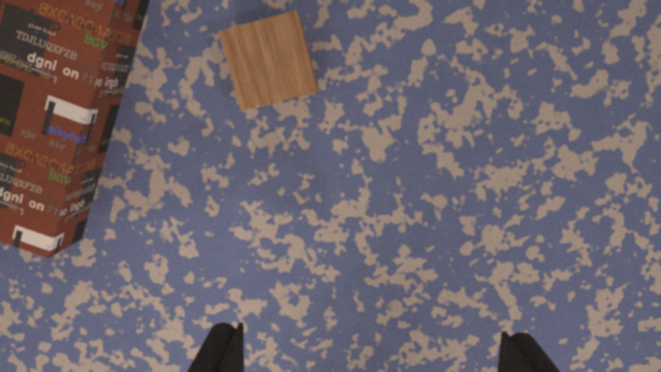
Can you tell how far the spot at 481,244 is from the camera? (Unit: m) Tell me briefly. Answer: The spot at 481,244 sits 0.26 m from the camera.
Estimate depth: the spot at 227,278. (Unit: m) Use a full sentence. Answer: The z-distance from the camera to the spot at 227,278 is 0.26 m.
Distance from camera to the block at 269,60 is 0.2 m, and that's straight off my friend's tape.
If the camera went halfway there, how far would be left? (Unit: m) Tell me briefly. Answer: That would be 0.1 m.
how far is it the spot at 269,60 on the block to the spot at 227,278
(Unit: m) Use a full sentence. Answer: Measured point to point, the spot at 269,60 on the block and the spot at 227,278 are 0.13 m apart.
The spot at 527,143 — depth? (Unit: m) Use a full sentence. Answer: The distance between the lens and the spot at 527,143 is 0.24 m.
